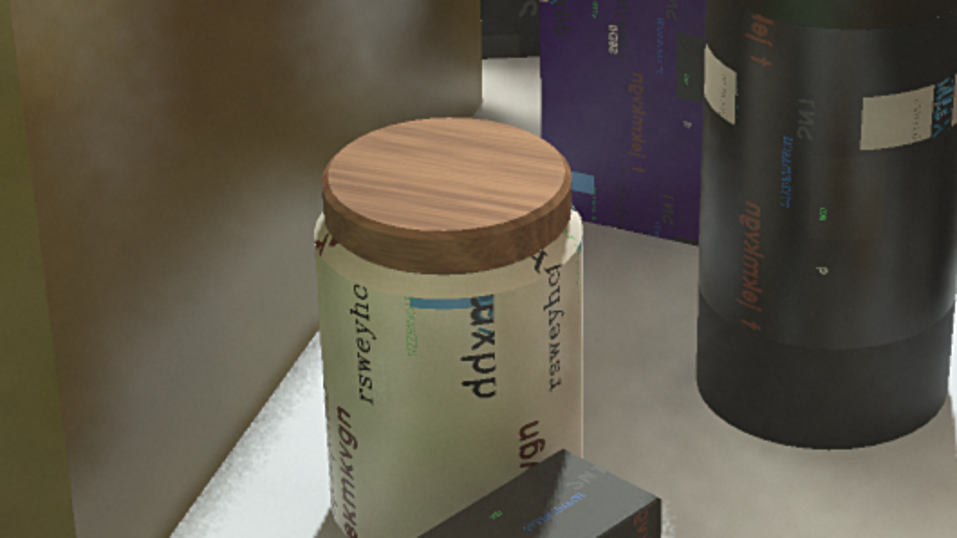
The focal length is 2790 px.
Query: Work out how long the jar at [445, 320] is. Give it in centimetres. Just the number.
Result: 12.1
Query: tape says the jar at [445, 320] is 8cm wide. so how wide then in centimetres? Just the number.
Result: 8
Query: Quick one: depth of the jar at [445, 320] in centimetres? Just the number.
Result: 82.8
